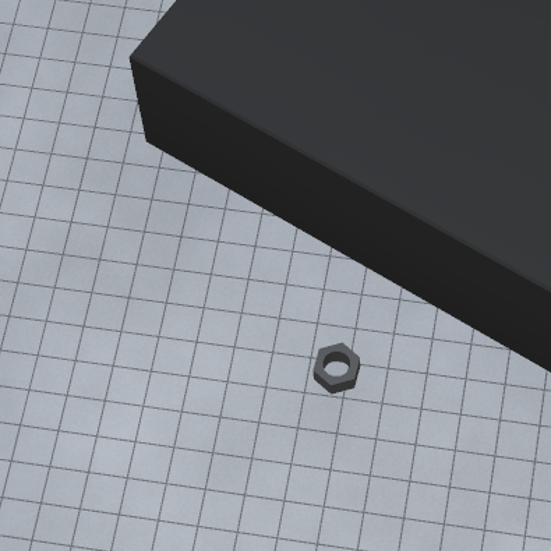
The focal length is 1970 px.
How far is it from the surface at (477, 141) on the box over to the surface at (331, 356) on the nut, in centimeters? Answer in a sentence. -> The 3D distance between the surface at (477, 141) on the box and the surface at (331, 356) on the nut comes to 7.9 cm.
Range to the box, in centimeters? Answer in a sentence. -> The range from the camera to the box is 57.6 cm.
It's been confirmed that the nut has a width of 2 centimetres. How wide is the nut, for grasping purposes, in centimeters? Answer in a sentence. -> The nut measures 2 cm across.
